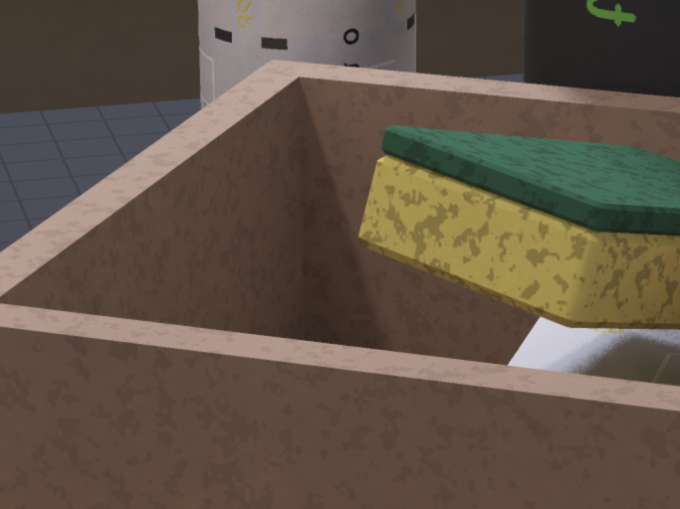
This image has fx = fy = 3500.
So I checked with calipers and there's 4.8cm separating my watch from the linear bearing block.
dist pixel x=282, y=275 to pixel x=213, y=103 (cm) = 5.2
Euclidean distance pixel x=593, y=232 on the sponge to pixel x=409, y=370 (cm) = 5
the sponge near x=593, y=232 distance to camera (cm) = 71.3
